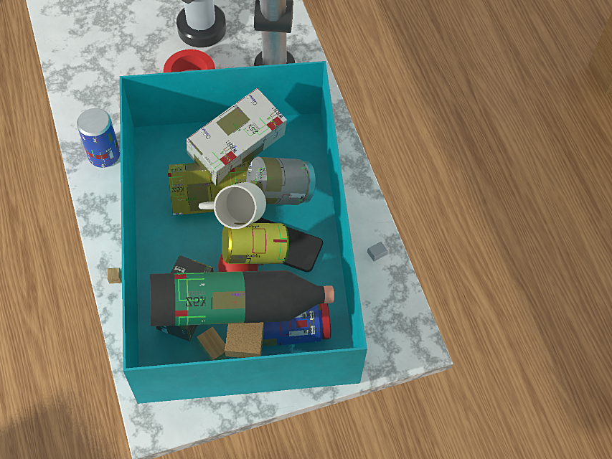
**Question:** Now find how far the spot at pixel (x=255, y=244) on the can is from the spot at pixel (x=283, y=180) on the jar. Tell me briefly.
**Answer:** Estimated: 0.5 ft.

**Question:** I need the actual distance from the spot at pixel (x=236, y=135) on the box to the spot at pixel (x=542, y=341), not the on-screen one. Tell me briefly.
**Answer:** About 4 ft.

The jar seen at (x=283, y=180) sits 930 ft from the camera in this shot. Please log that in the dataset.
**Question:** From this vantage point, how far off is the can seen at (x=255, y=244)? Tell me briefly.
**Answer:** The camera is 5.4 ft from the can seen at (x=255, y=244).

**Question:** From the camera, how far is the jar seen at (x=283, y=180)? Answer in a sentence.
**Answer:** I think there's been a mix-up: it looks like 5.7 ft, not 930 ft.

